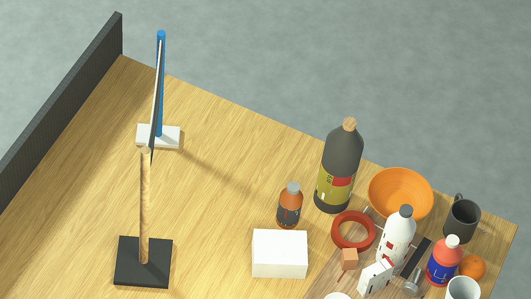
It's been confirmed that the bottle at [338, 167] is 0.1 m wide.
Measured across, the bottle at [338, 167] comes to 0.1 m.
